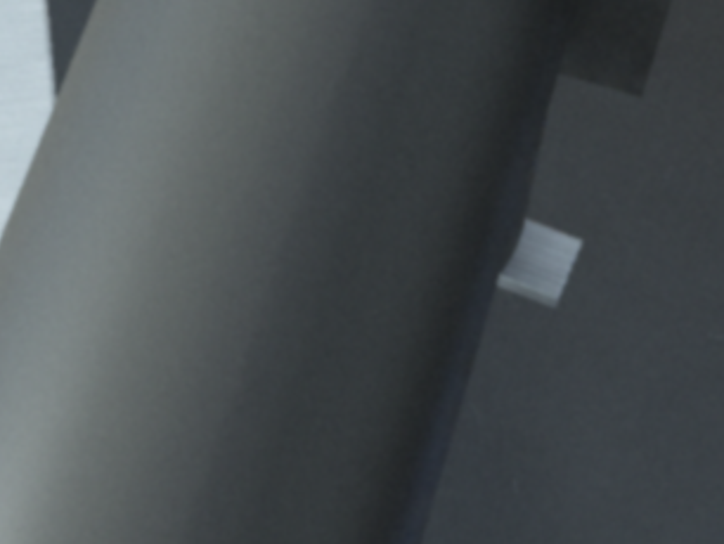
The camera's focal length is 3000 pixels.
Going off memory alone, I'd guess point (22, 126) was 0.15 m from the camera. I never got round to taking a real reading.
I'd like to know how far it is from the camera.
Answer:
Its depth is about 1.243 m.
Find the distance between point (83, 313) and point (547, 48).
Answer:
Looks like 0.1 m.
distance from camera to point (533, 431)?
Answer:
Roughly 2.156 m.
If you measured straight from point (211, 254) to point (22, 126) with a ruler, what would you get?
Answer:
Close to 0.832 m.
